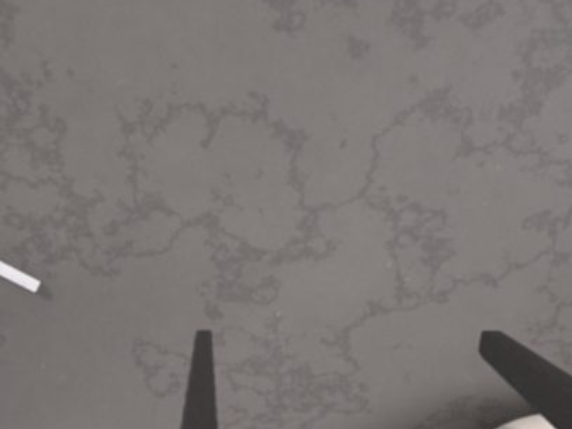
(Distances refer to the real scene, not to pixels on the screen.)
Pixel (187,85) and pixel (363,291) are 113 millimetres apart.
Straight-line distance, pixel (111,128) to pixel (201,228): 52 millimetres.
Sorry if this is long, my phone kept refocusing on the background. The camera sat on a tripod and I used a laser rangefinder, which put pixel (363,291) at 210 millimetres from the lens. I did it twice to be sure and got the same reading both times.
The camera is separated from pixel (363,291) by 210 millimetres.
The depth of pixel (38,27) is 138 millimetres.
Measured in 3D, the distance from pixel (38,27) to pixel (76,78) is 21 millimetres.
